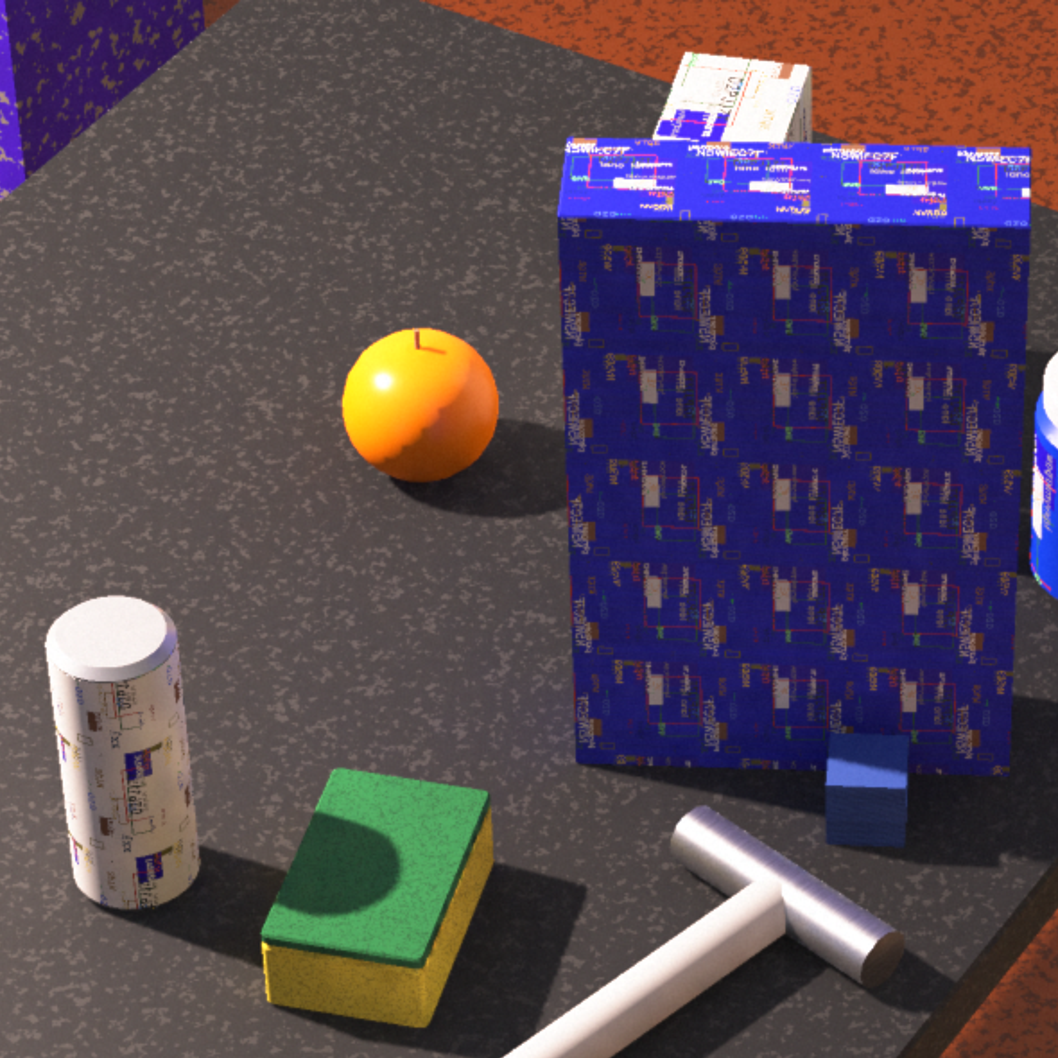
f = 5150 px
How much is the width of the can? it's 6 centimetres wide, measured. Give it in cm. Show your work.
True size = 6.0 cm (your figure)
There's nothing to calculate: the width is 6.0 cm.
